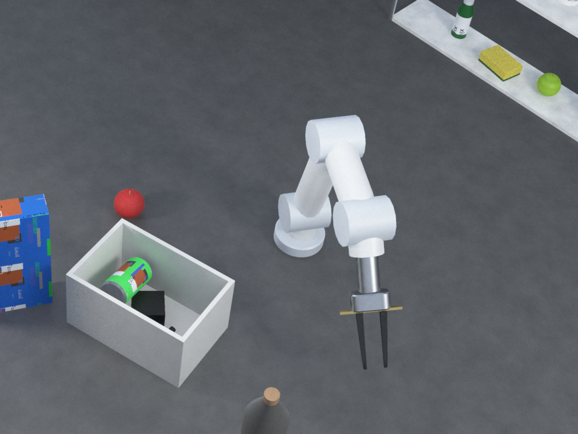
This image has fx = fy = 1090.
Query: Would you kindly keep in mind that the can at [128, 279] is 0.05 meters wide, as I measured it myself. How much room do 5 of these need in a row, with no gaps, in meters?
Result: 0.25 meters
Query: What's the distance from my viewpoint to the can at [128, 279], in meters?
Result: 1.85 meters
